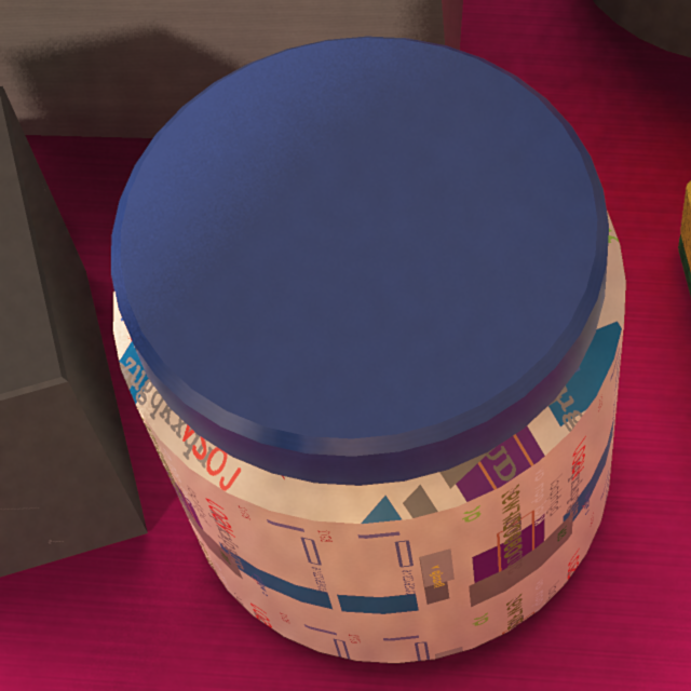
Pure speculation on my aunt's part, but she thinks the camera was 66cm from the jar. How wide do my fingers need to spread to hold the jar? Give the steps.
Distance ≈ 28.5 cm
Opposite edges: (118, 349), (621, 349)
Size in pixels = 621 − 118 = 503 px
Focal length ≈ 1670 px
True size = distance × size in pixels / focal length = 28.5 × 503 / 1670 = 8.6 cm
